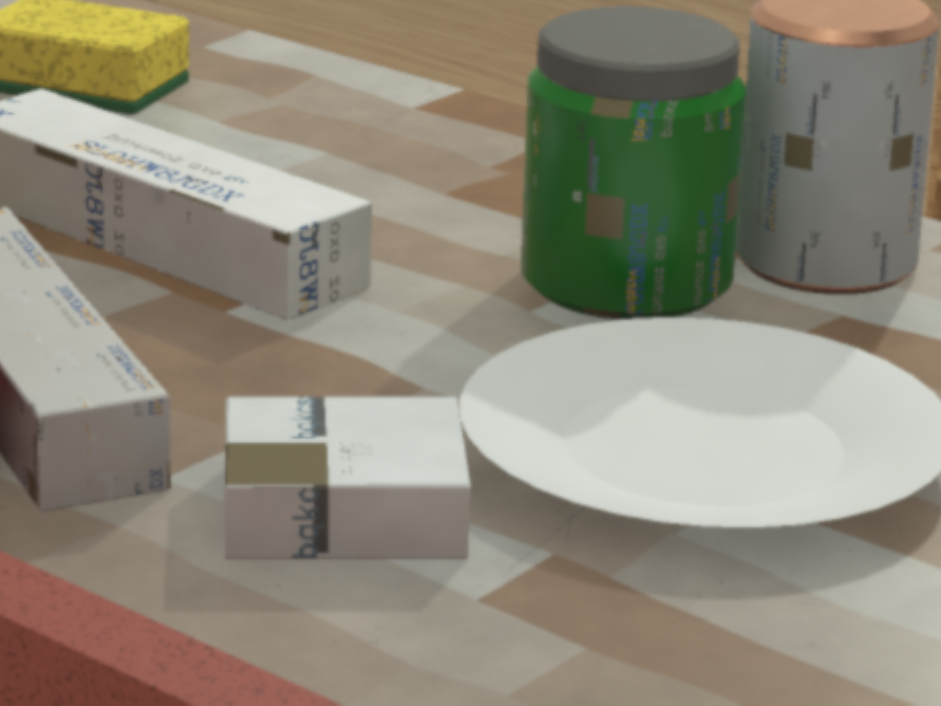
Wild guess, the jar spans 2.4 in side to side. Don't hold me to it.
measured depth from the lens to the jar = 44.4 in
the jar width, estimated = 3.2 in
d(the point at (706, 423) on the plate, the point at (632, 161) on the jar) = 4.6 in
